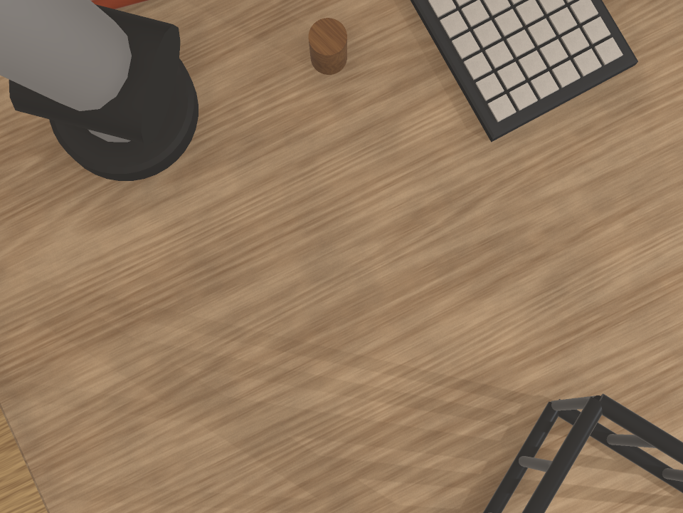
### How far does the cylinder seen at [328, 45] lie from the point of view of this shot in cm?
90.1

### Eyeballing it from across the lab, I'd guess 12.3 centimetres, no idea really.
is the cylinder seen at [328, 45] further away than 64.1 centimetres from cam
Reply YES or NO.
YES.

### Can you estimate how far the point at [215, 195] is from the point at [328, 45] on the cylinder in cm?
14.5

